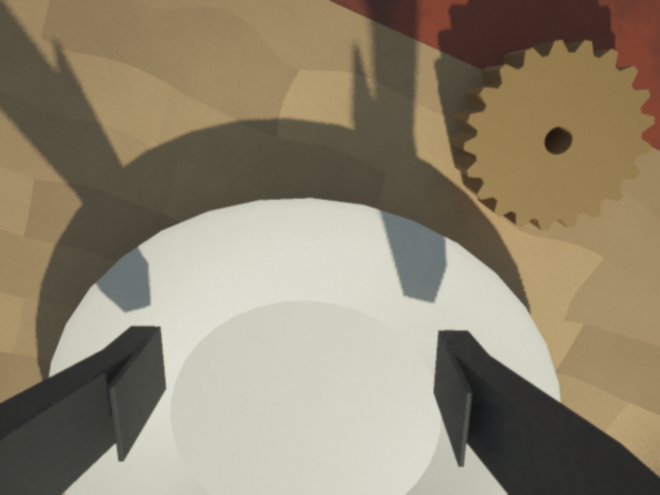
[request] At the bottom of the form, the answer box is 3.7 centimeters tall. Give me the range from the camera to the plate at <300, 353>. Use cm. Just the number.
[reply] 18.3
